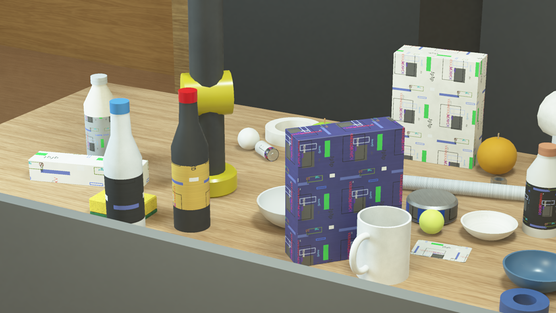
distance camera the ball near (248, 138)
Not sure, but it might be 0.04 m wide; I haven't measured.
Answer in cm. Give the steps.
Real span: about 4.1 cm
Endpoints: (238, 138), (259, 138)
Span in pixels = 259 - 238 = 21 px
Focal length: about 1070 px
Distance from the camera = focal length * real span / span in pixels = 1070 * 4.1 / 21 = 208.9 cm
